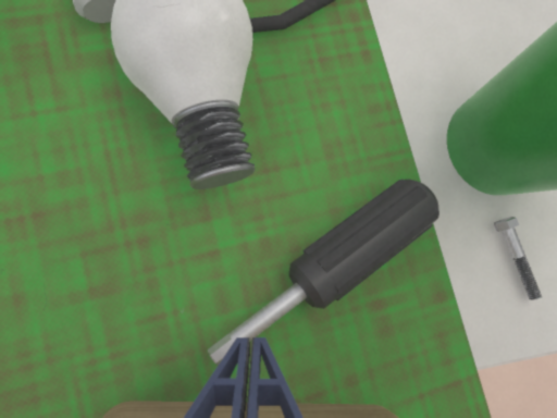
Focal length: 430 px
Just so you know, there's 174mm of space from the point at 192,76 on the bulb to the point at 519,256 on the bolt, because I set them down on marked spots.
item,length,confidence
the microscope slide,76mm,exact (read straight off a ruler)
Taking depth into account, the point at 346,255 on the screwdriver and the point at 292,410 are 76mm apart.
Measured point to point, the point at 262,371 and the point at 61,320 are 86mm apart.
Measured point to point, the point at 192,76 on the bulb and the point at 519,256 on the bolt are 174mm apart.
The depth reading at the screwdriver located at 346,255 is 174mm.
